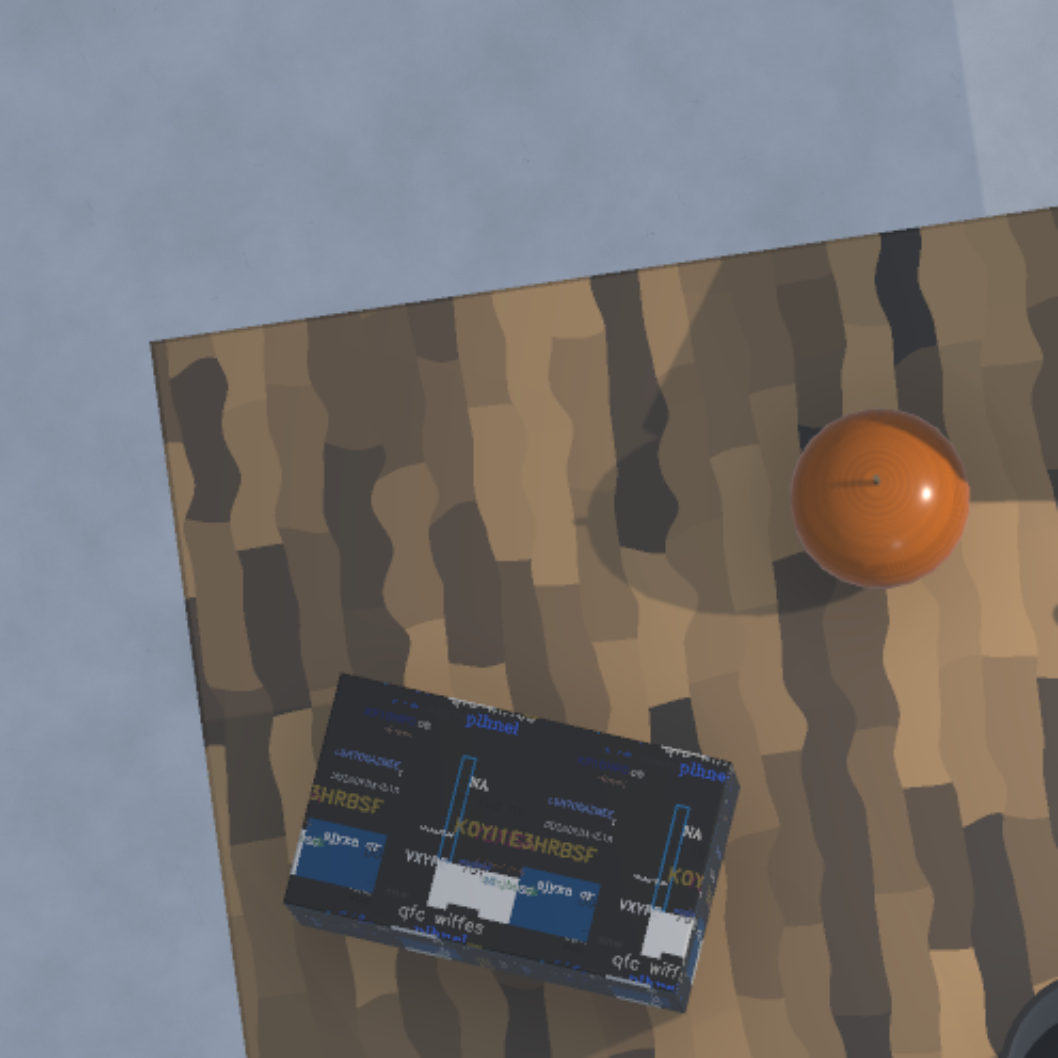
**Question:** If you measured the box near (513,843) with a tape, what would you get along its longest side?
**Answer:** ~0.5 feet

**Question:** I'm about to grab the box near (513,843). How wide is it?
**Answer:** ~0.3 feet

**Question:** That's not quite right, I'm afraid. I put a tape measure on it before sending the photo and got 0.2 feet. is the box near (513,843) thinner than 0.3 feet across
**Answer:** yes

